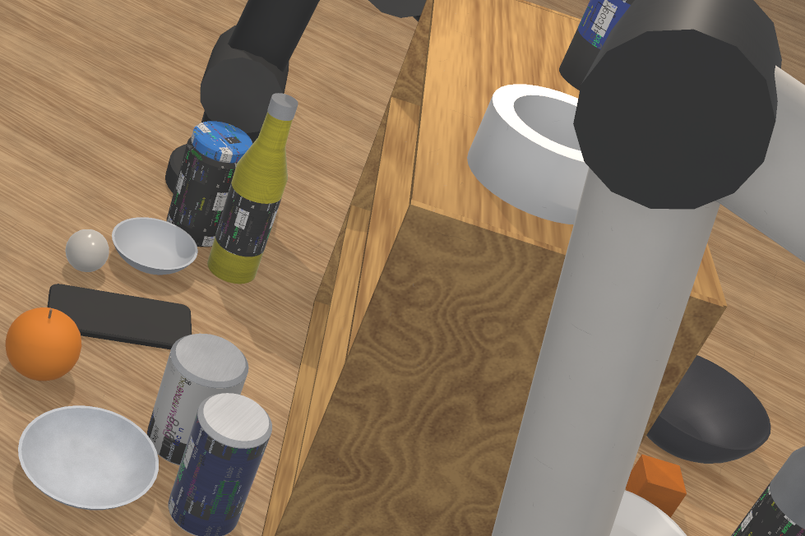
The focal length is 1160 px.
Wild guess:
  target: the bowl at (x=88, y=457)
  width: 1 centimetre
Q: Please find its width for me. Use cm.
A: 12.5 centimetres
